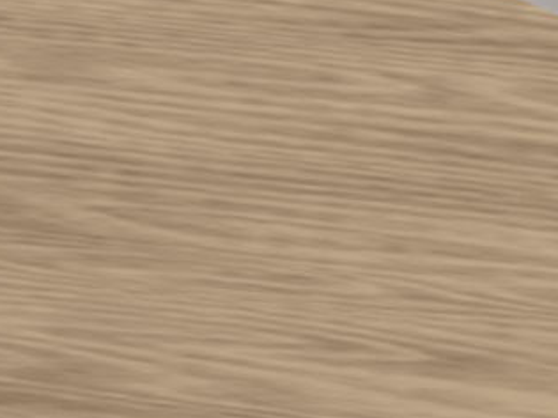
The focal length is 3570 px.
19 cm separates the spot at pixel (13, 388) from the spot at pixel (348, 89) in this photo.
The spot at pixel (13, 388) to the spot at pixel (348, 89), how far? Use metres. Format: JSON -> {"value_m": 0.19}
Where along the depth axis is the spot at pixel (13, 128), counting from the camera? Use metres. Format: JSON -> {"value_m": 1.44}
